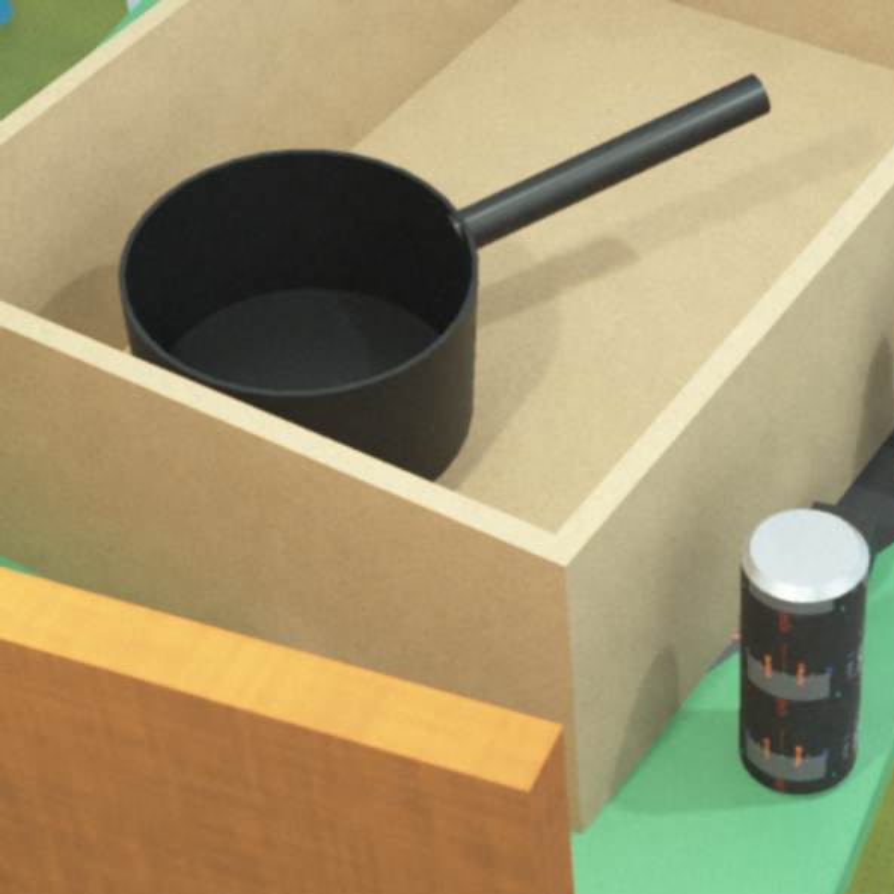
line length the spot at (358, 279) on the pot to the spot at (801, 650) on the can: 373 mm
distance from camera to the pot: 1249 mm
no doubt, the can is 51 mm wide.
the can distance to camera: 984 mm
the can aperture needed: 51 mm
